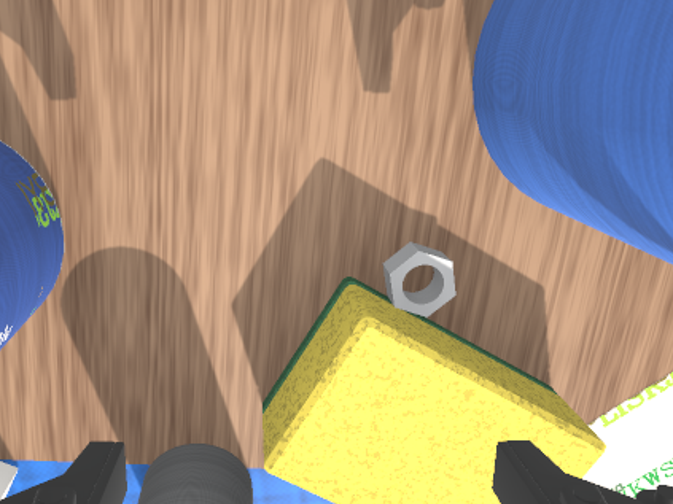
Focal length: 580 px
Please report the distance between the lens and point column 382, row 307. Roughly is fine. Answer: 17cm
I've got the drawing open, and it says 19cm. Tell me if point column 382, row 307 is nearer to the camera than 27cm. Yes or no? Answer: yes
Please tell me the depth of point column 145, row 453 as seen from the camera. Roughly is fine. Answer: 22cm
